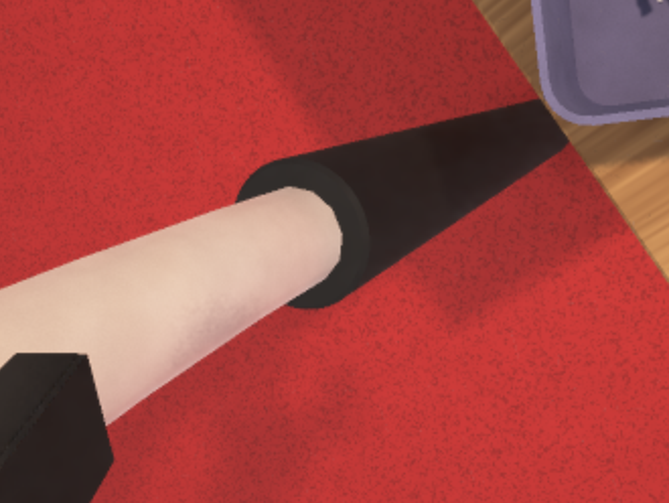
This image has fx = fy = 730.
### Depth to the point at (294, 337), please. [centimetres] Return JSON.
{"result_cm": 137}

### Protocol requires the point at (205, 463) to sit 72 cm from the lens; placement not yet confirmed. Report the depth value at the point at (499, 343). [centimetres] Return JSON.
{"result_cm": 119}

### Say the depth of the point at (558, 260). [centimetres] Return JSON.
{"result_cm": 111}

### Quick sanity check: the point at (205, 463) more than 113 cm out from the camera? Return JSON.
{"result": true}

